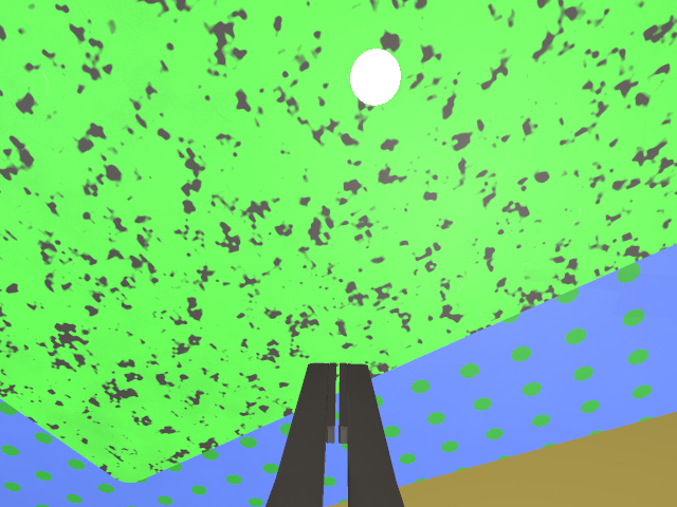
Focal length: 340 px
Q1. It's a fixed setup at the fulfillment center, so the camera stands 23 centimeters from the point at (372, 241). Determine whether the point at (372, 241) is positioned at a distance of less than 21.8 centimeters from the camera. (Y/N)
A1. N

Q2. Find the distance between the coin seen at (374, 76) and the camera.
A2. 18.6 centimeters

